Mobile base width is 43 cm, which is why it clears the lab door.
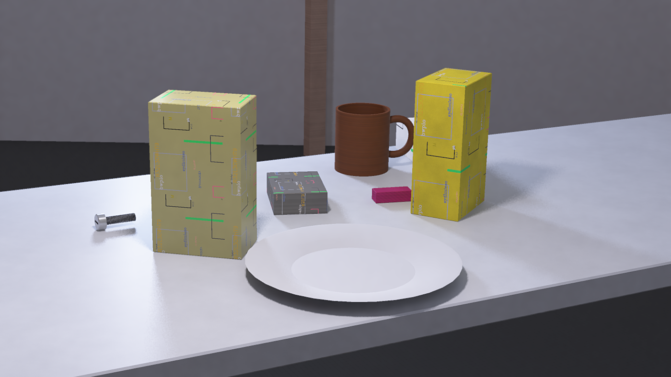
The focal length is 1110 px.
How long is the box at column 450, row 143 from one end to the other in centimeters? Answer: 18 cm
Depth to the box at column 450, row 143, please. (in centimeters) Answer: 129 cm
